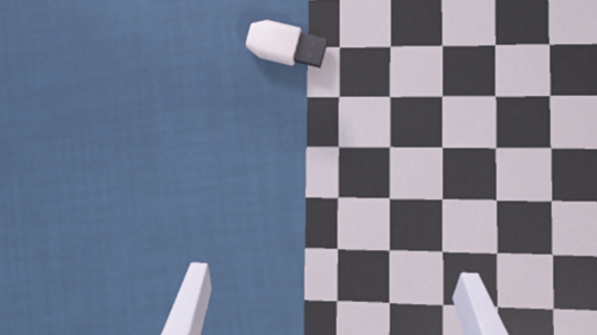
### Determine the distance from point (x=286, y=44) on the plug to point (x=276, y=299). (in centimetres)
That's roughly 10.9 cm.

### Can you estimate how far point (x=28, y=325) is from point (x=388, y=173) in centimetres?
Close to 17.6 cm.

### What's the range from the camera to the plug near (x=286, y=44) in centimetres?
Approximately 18.7 cm.

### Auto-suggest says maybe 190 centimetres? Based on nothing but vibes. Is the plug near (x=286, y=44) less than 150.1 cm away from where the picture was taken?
Yes

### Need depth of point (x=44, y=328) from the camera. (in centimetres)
20 cm or so.

